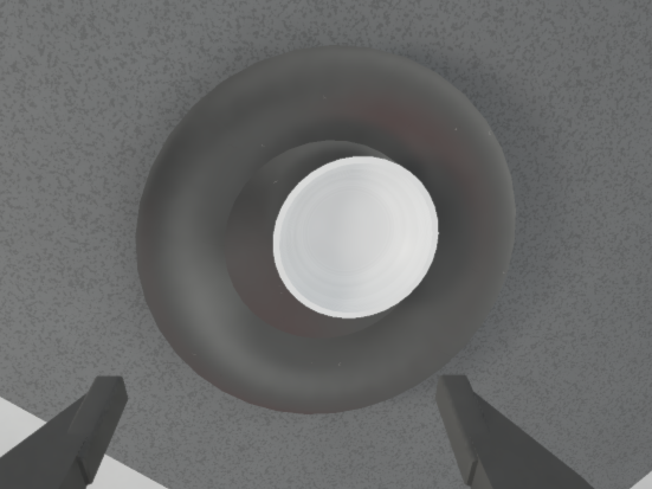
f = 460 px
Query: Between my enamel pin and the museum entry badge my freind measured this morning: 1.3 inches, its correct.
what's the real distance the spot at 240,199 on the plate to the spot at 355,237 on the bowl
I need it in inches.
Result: 2.5
